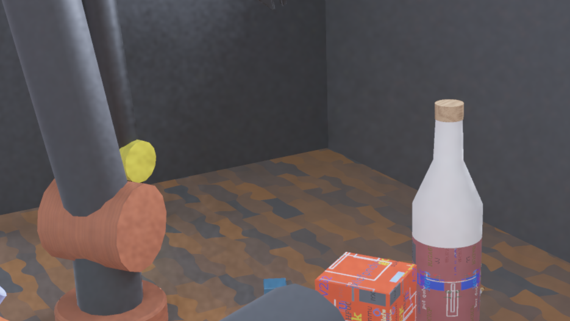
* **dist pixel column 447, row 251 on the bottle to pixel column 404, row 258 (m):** 0.34
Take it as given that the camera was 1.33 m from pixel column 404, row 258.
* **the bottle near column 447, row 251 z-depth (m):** 1.008
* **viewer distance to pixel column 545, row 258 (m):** 1.317
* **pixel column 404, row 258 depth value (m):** 1.33
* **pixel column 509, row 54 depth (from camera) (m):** 1.327
